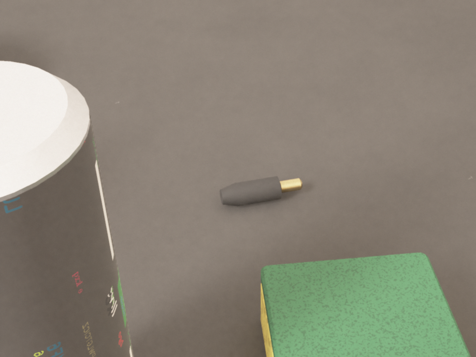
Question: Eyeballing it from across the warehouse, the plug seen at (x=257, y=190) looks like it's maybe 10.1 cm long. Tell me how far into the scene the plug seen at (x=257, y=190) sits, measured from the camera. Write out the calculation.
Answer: Actual size ≈ 3.9 cm
Endpoints: (220, 197), (301, 183)
Apparent size = sqrt((301 - 220)^2 + (197 - 183)^2) = 82 px
Focal length ≈ 710 px
Depth = focal length * actual size / apparent size = 710 * 3.9 / 82 = 33.8 cm
